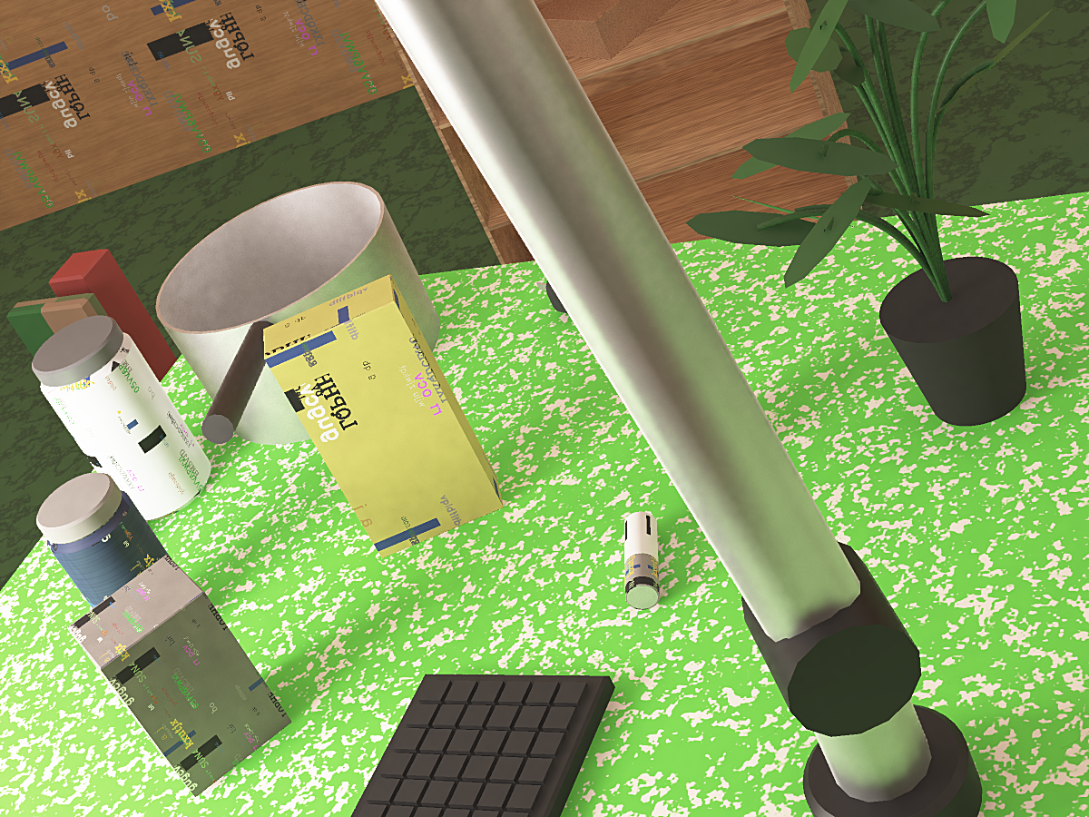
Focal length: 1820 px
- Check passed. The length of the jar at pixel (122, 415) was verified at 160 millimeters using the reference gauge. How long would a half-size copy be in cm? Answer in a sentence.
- It works out to 8 cm.
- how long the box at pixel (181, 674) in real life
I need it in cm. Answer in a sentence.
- The span of the box at pixel (181, 674) along its longest direction is 12.9 cm.
